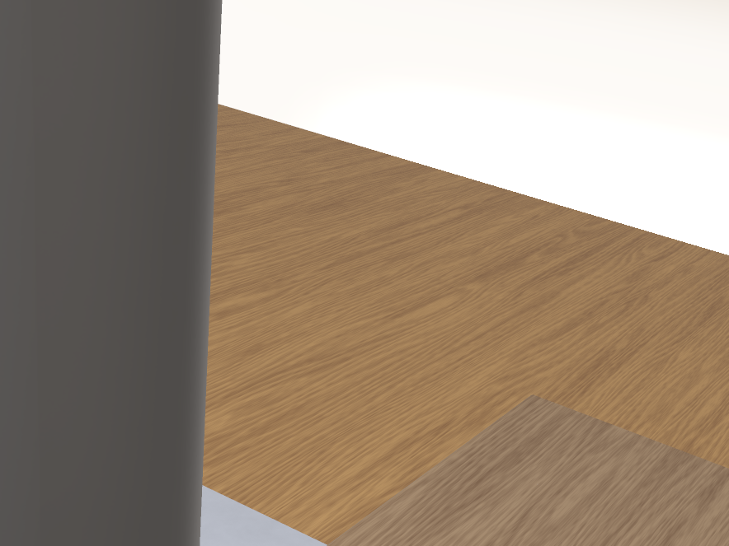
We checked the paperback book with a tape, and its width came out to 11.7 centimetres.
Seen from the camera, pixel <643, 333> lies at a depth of 346.9 centimetres.
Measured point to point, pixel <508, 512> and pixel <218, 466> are 172.5 centimetres apart.
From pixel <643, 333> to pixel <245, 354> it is 128.7 centimetres.
